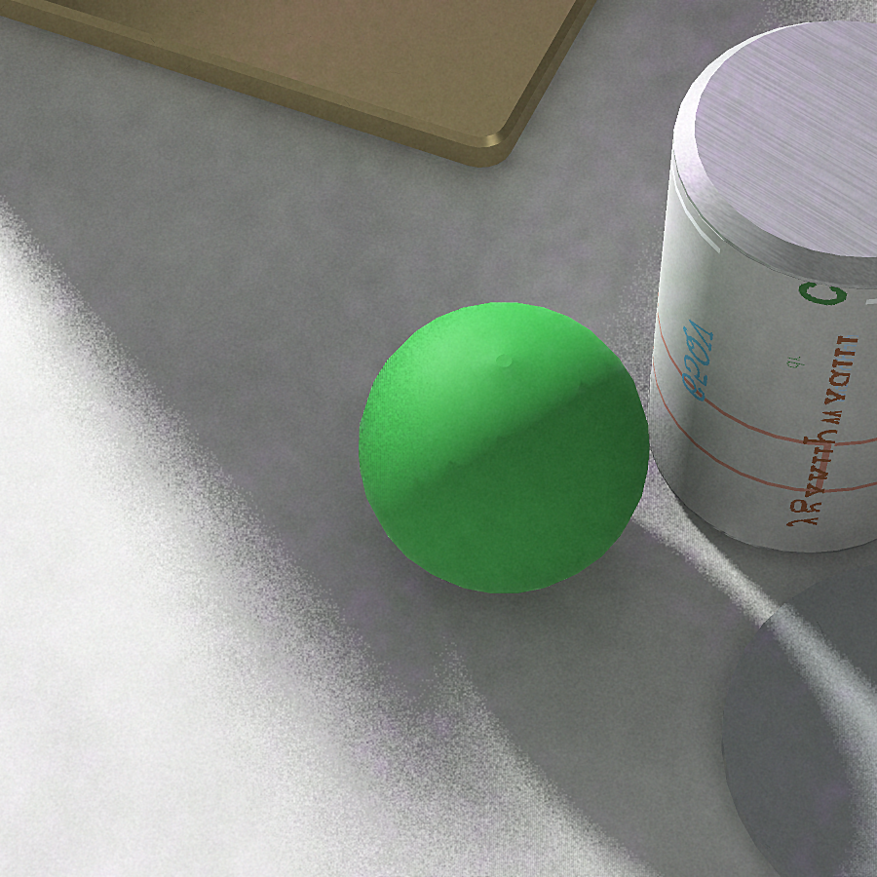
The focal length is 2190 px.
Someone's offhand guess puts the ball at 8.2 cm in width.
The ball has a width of 6.5 cm.
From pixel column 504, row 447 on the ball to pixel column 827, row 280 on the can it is 7.9 cm.
